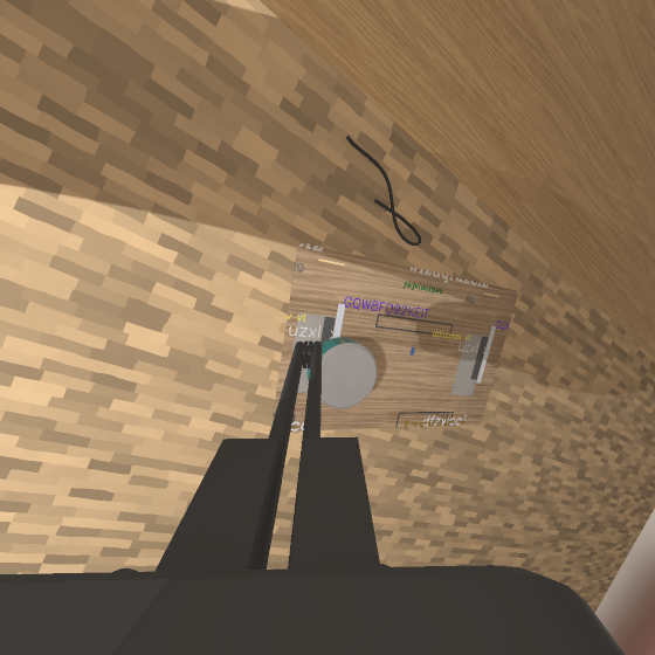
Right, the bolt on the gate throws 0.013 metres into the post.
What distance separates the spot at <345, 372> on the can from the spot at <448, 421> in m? 0.242 metres
